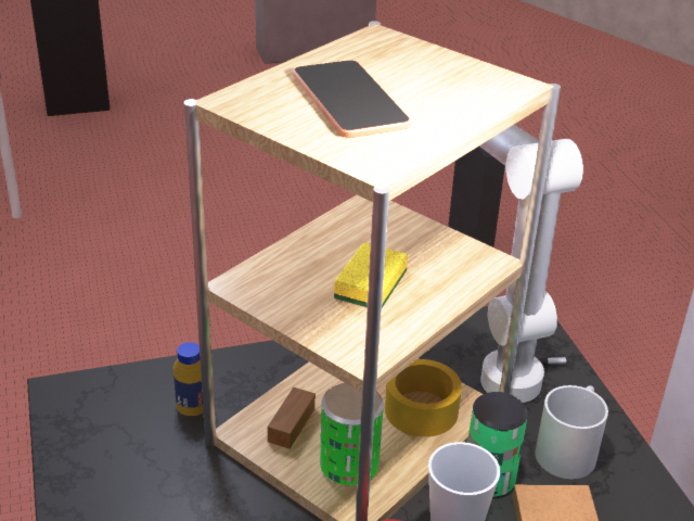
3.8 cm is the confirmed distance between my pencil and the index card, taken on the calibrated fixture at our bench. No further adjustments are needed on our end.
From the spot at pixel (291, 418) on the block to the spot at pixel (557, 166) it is 45.9 cm.
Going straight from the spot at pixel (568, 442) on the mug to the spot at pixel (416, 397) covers 22.1 cm.
